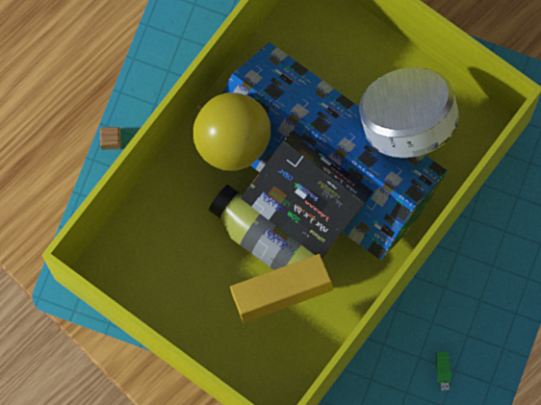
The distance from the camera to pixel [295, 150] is 6.9 feet.
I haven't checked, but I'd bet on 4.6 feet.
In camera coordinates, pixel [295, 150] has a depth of 6.9 feet.
